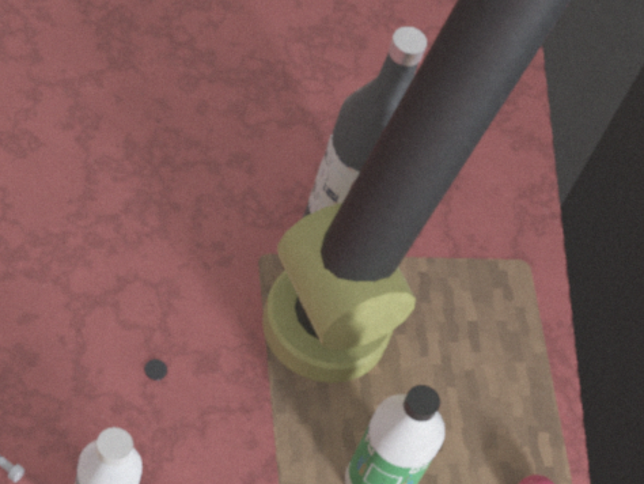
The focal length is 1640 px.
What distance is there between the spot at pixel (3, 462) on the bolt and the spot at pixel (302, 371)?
A string stretched from the spot at pixel (3, 462) on the bolt to the spot at pixel (302, 371) would measure 0.3 m.
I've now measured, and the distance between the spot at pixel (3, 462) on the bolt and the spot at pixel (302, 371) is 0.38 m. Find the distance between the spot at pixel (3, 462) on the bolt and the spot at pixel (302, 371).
Measured point to point, the spot at pixel (3, 462) on the bolt and the spot at pixel (302, 371) are 0.38 m apart.
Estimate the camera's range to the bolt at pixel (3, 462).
The bolt at pixel (3, 462) has a depth from the camera of 1.84 m.
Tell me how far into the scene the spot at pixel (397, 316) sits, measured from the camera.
The depth of the spot at pixel (397, 316) is 1.93 m.
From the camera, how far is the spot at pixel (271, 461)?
Along the camera's viewing axis, the spot at pixel (271, 461) is 1.93 m out.
